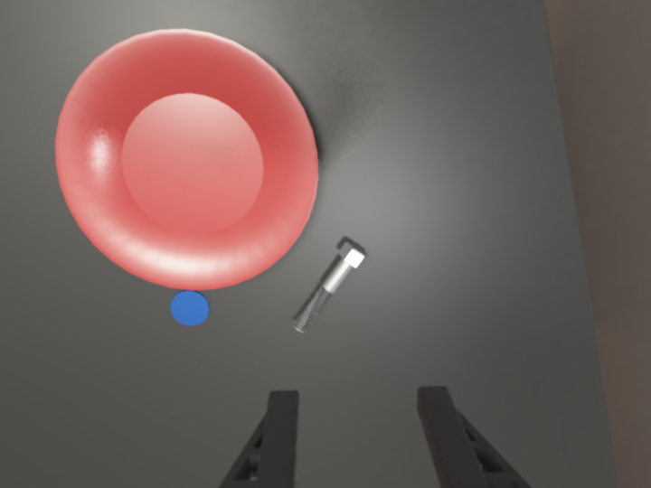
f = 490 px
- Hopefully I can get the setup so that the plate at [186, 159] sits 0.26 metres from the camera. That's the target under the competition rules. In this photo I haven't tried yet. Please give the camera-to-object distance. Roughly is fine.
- 0.3 metres.
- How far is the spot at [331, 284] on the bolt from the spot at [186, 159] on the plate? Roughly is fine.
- 0.12 metres.
